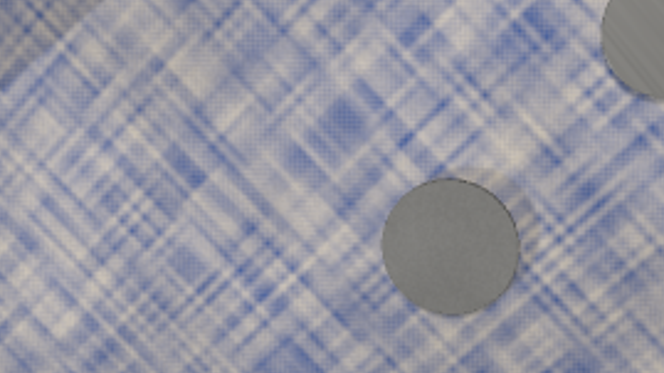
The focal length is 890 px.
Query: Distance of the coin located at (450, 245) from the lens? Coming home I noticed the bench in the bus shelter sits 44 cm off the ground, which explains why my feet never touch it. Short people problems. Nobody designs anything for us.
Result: about 15.9 cm
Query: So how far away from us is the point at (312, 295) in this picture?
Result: about 17 cm
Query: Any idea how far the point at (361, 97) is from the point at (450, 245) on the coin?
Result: about 3.1 cm
